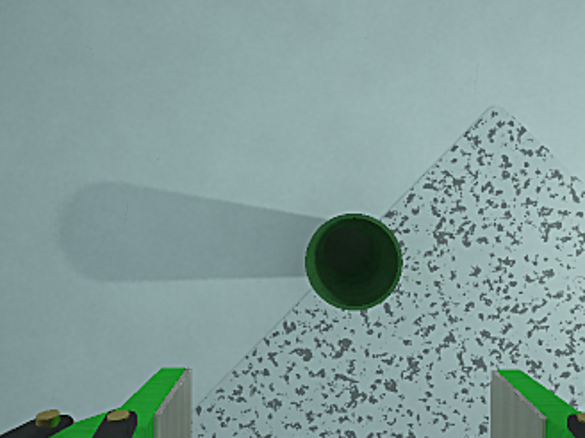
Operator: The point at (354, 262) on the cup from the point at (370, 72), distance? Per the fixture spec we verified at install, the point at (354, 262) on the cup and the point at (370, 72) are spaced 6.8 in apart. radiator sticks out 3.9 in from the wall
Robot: Using the given value, 6.8 in.
